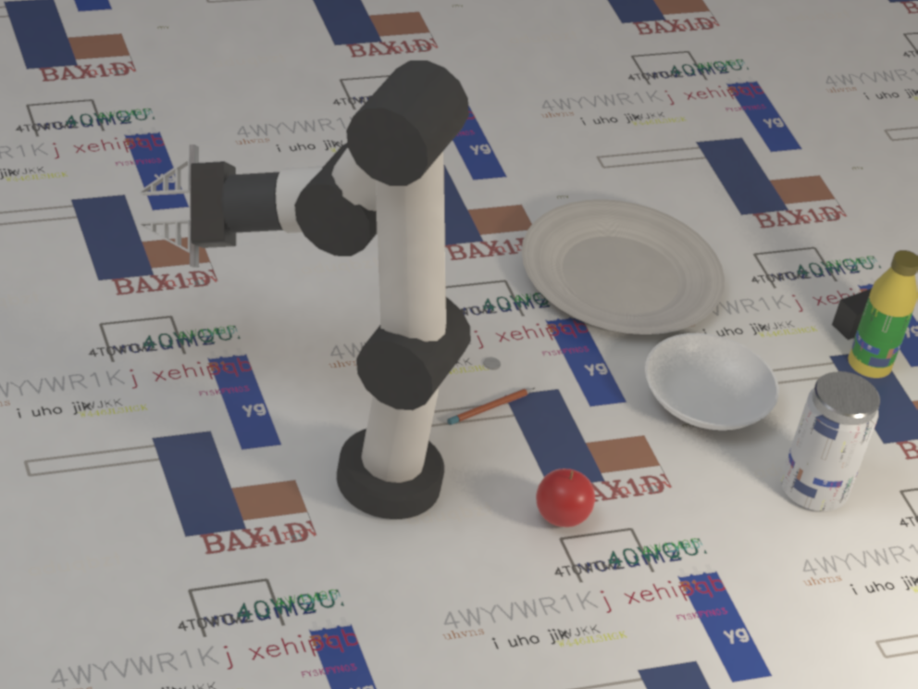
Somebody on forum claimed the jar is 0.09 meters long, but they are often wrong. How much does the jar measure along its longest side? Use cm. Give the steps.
Depth ≈ 268.1 cm
Opposite edges: (808, 507), (853, 374)
Size in the image = √((853 − 808)² + (507 − 374)²) = 140 px
Focal length ≈ 2550 px
Actual size = depth × size in the image ÷ focal length = 268.1 × 140 ÷ 2550 = 14.7 cm
